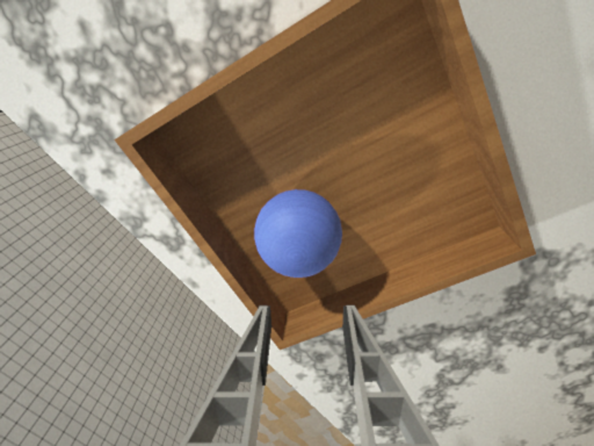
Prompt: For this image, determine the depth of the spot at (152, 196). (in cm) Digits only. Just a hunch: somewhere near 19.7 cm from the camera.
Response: 26.1

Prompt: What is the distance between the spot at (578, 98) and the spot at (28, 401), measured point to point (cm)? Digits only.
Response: 66.2

